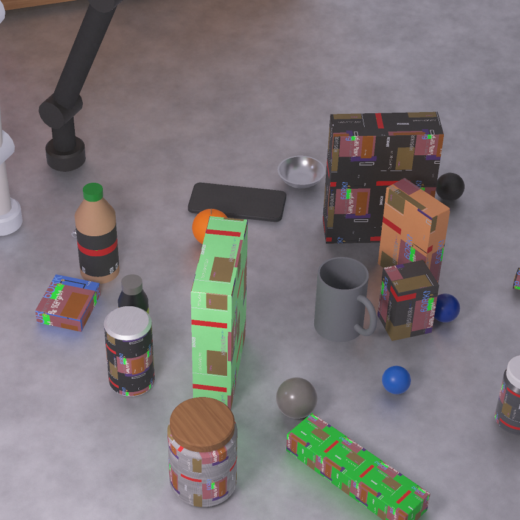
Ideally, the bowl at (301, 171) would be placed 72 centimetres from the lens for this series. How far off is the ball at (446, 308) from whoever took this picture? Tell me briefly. The ball at (446, 308) is at a depth of 180 centimetres.
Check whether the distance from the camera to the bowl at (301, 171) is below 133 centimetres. no
